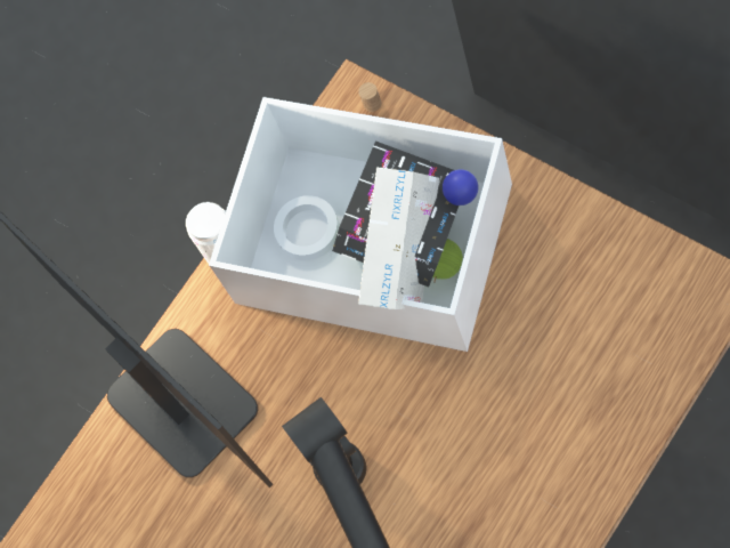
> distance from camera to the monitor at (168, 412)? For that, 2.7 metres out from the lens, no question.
2.7 metres
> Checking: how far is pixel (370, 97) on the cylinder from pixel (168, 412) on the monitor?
About 0.64 metres
